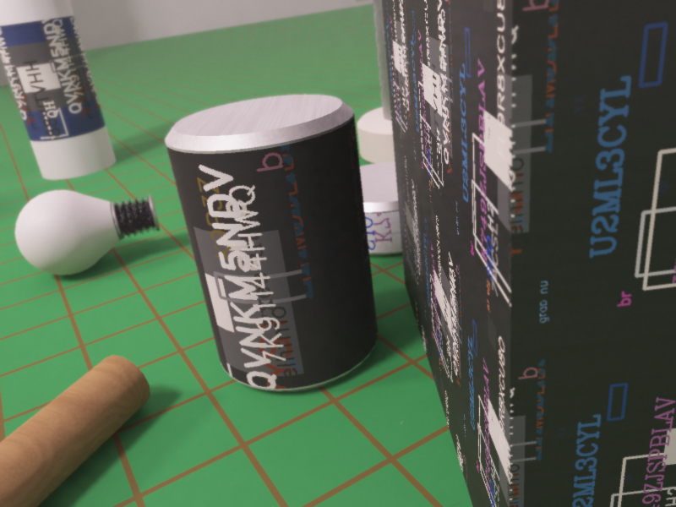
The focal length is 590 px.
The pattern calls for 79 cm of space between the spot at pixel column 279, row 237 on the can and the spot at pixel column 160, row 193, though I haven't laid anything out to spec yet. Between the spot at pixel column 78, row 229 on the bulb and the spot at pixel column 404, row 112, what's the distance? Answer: Approximately 22.8 cm.
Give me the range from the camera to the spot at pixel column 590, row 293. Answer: Roughly 10.9 cm from the viewpoint.
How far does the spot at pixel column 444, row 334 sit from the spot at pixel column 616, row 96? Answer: approx 11.7 cm
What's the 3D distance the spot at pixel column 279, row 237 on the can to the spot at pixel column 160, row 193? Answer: 34.2 cm or so.
